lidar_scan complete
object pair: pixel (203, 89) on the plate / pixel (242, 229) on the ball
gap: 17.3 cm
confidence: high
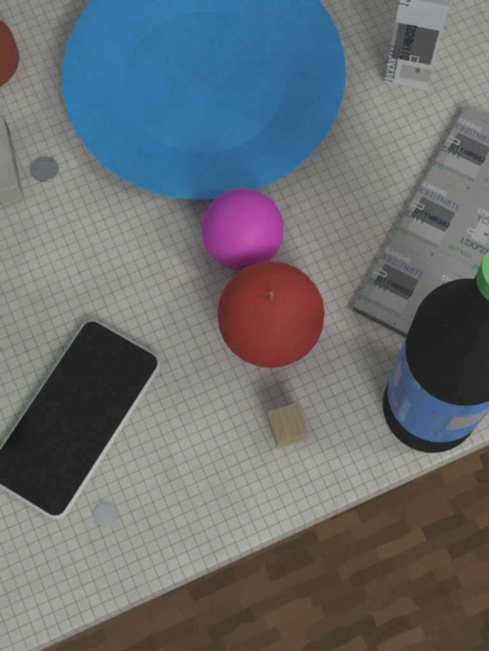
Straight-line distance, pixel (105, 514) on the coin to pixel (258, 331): 18.6 cm.
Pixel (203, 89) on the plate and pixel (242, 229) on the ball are 17.3 cm apart.
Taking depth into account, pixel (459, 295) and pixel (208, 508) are 29.7 cm apart.
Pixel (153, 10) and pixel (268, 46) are 10.8 cm apart.
